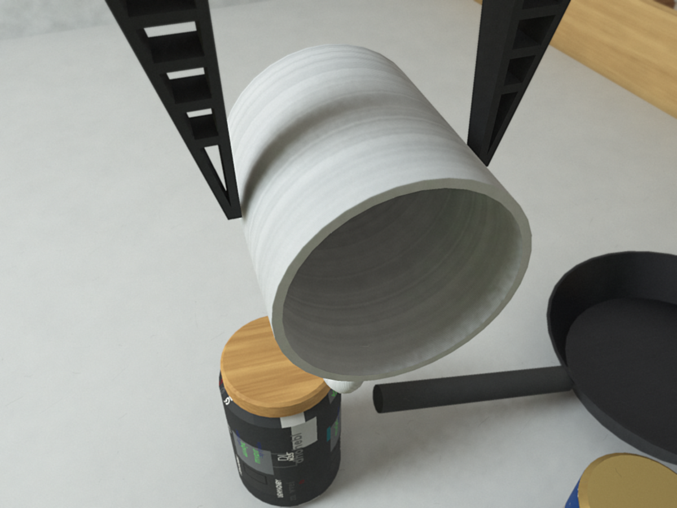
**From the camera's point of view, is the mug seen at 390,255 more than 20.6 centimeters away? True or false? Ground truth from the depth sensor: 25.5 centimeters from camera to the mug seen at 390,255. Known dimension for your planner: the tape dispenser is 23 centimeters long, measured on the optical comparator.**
True.

